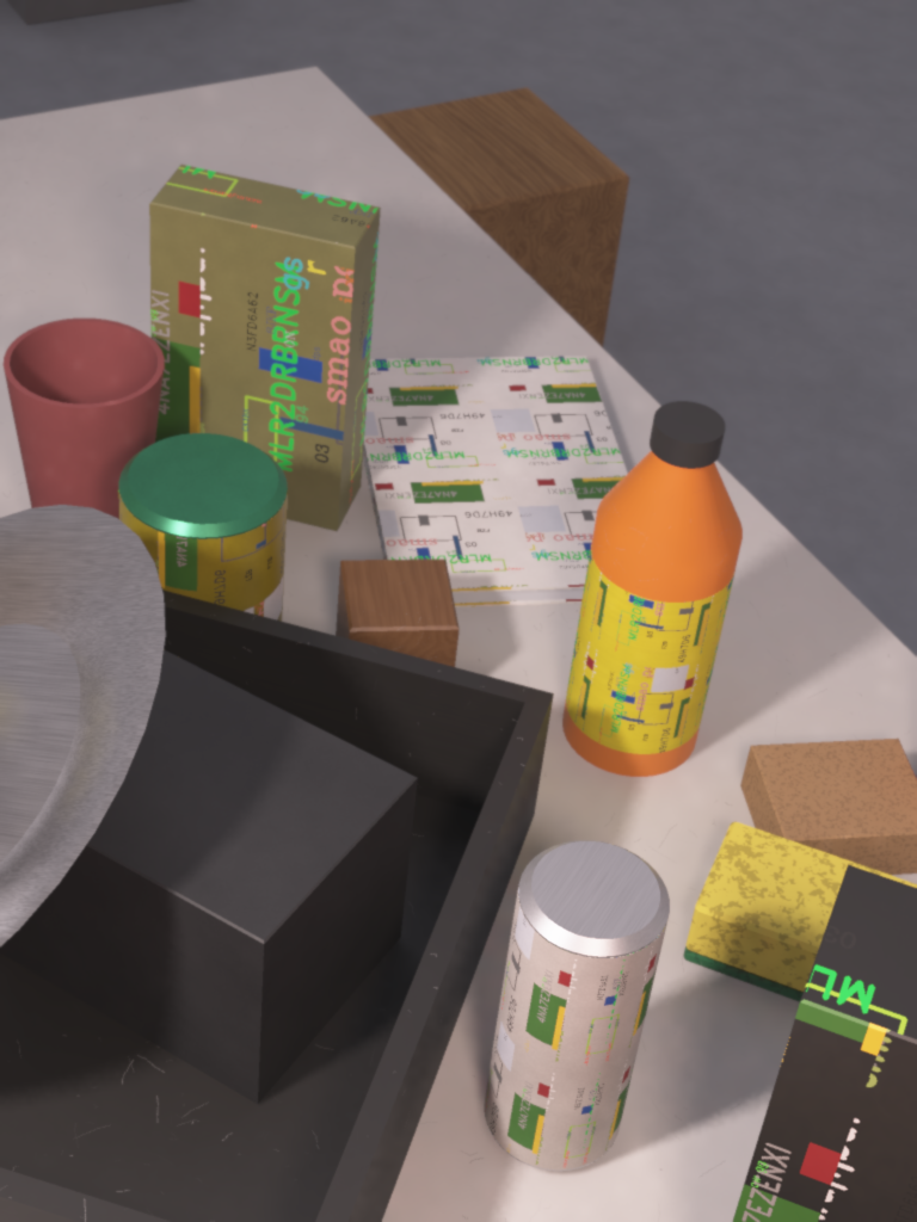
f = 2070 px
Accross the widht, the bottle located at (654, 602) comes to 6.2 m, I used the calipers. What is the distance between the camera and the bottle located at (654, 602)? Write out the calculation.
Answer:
6.2 m can't be right, so I'll go by the picture.
True size ≈ 6.2 cm
Edges: (586, 576), (728, 601)
Size in pixels = √((728 − 586)² + (601 − 576)²) = 144 px
Distance = focal length × true size ÷ size in pixels = 2070 × 6.2 ÷ 144 = 89.1 cm
